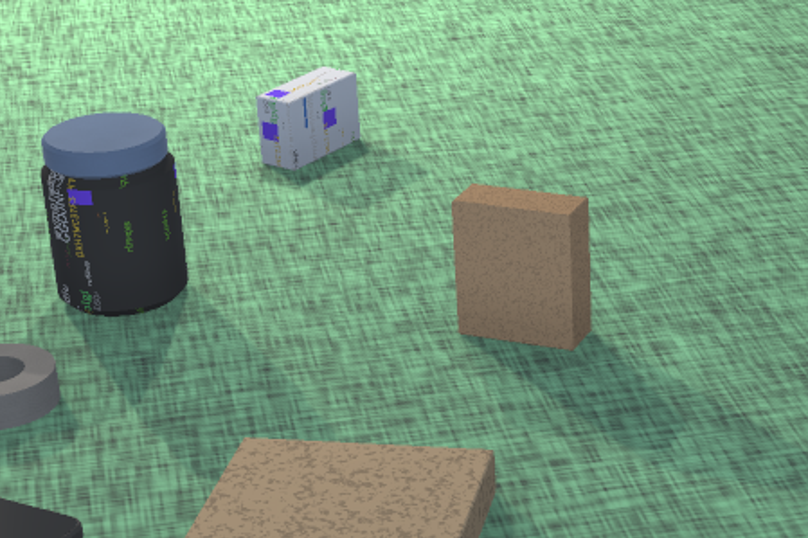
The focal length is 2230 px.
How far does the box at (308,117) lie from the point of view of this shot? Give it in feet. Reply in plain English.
4.7 ft, roughly.

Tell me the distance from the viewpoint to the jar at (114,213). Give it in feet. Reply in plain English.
The camera is 4 ft from the jar at (114,213).

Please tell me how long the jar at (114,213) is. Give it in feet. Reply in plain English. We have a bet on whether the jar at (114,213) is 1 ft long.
I'd say 0.4 ft.

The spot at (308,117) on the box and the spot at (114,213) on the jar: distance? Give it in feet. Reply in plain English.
0.8 ft or so.

